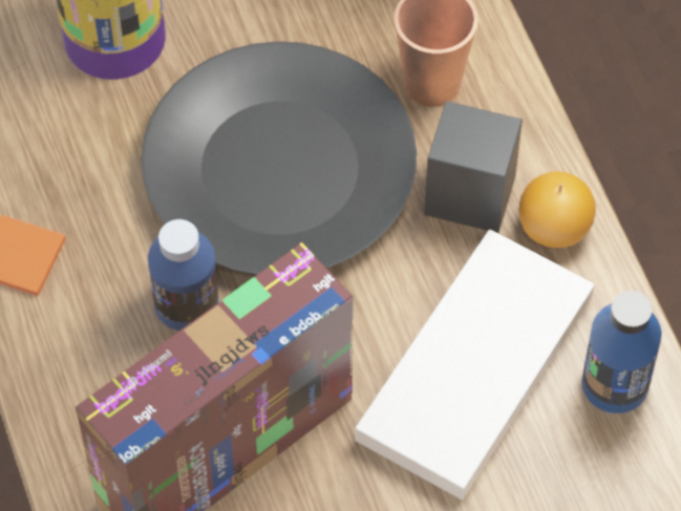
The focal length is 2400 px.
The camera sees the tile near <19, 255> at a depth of 2 m.
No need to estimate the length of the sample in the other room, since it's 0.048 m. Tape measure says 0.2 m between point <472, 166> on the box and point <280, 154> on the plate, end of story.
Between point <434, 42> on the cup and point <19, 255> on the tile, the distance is 0.4 m.
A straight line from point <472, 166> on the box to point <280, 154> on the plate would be 0.2 m long.
